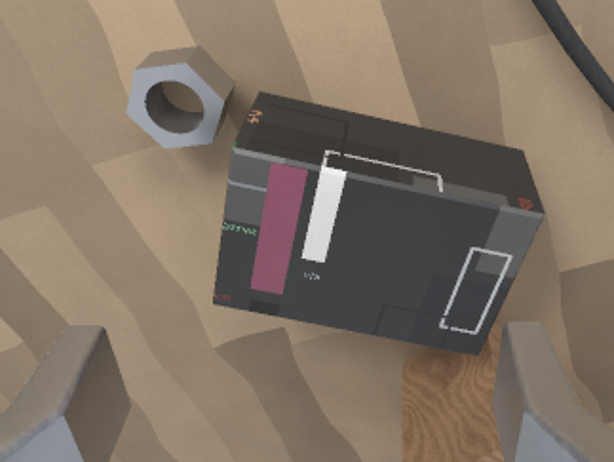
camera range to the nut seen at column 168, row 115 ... 136 mm
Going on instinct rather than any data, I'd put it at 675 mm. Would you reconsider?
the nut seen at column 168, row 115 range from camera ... 136 mm
